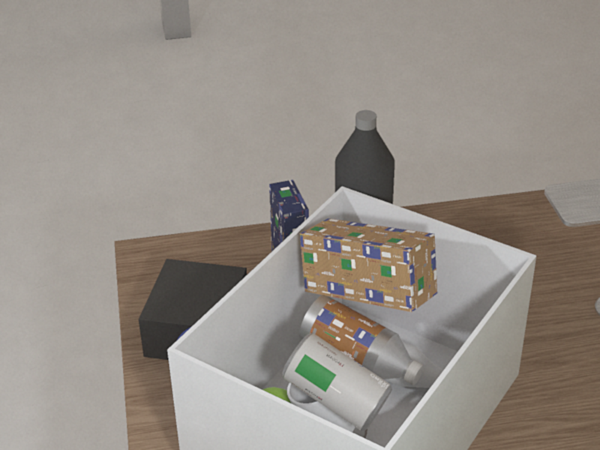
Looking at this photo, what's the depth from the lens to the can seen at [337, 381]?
1.27 metres

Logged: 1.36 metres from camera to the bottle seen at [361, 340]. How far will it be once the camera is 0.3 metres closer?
1.06 metres

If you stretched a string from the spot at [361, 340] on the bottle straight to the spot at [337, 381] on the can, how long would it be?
0.12 metres

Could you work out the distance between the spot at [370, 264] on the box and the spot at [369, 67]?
2.2 metres

